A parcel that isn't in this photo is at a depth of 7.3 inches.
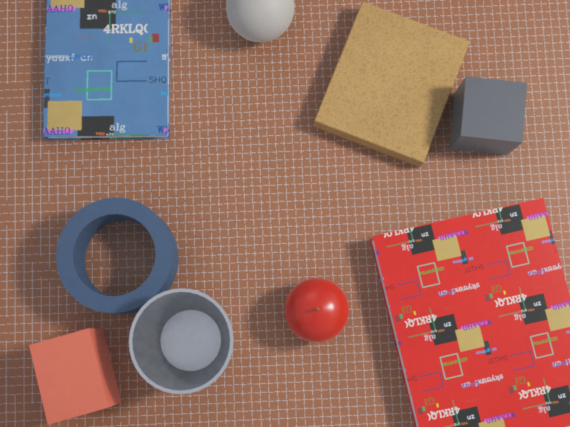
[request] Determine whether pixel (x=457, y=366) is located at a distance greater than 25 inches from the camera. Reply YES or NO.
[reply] YES
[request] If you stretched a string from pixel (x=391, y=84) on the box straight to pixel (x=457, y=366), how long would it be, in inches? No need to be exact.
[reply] 11 inches
